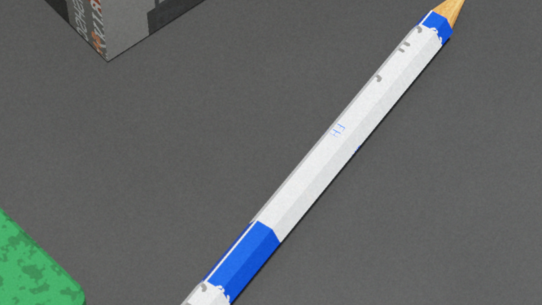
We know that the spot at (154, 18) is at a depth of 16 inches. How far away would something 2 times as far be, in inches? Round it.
32 inches
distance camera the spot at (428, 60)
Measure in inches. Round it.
16 inches
